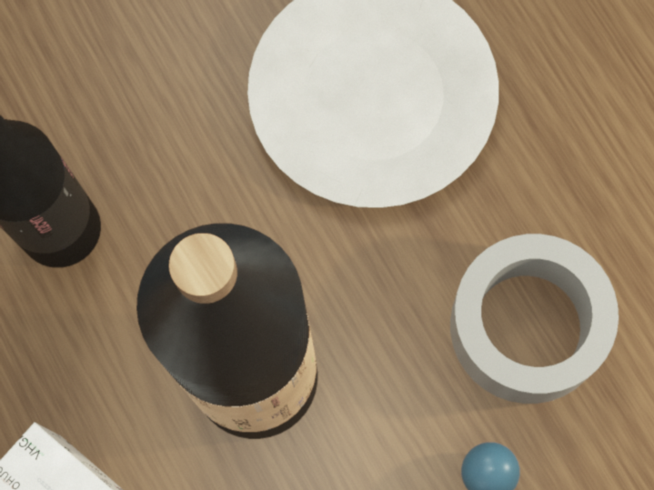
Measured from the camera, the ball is 32.1 inches away.
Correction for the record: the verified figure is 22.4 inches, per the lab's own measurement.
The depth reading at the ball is 22.4 inches.
